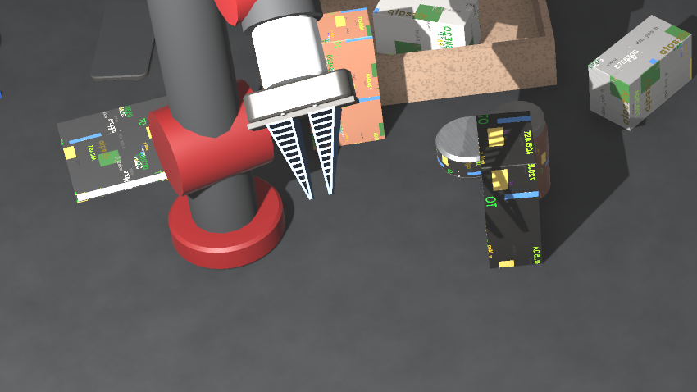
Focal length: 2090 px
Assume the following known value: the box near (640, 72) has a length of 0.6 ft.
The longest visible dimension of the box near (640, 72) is 0.6 ft.
